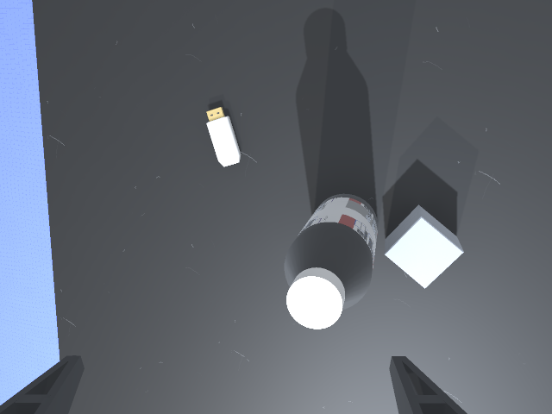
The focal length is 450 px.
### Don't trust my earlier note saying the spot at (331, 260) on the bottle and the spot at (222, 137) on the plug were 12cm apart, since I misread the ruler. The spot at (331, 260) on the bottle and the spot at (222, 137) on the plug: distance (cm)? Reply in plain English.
Measured in 3D, the distance from the spot at (331, 260) on the bottle to the spot at (222, 137) on the plug is 17.8cm.

